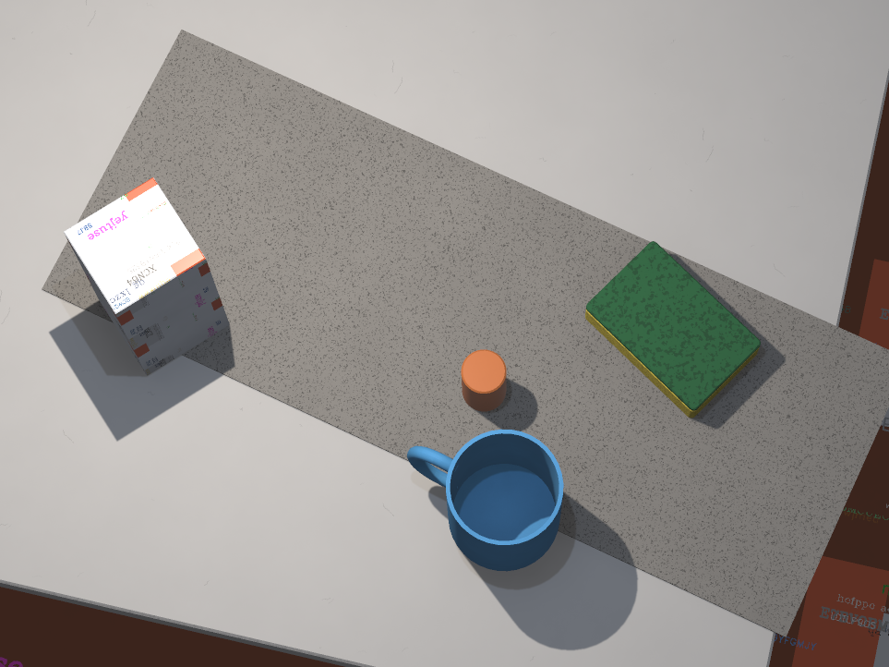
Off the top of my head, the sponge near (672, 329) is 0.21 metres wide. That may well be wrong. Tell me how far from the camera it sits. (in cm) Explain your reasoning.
True size ≈ 7.8 cm
Edge pixels: (636, 366), (707, 291)
Size in pixels = sqrt((707 - 636)^2 + (366 - 291)^2) = 103 px
Focal length ≈ 2790 px
Depth = focal length * true size / size in pixels = 2790 * 7.8 / 103 = 211.3 cm
